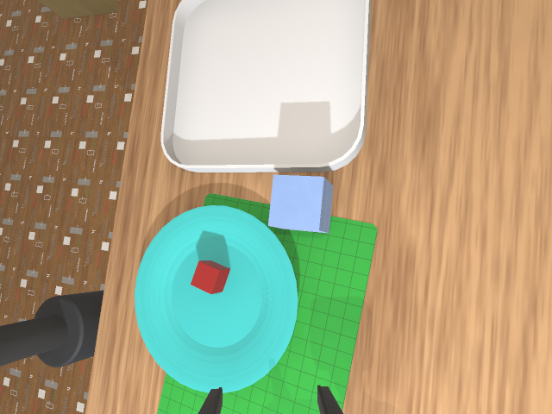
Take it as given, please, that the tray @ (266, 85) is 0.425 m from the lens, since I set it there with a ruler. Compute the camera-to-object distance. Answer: It's 0.425 m.
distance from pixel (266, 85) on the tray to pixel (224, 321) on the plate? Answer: 0.279 m
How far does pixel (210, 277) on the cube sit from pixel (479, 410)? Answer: Straight line: 0.283 m.
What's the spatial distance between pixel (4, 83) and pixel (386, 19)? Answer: I get 2.042 m.
